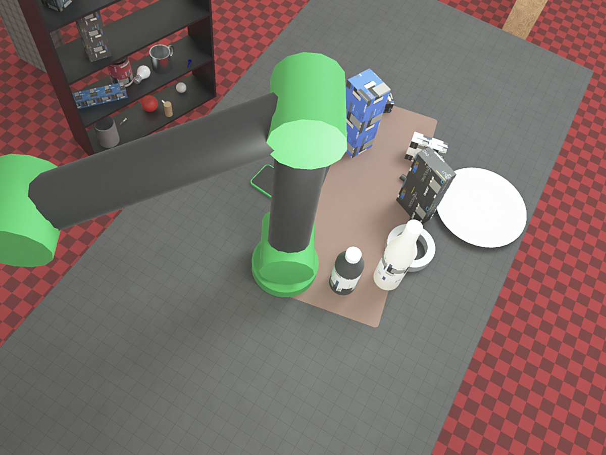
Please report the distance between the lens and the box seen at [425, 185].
1223 millimeters
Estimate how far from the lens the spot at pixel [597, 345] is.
2092 millimeters
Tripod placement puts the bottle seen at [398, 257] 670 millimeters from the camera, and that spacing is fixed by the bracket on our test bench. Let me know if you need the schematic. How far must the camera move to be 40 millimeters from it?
630 millimeters
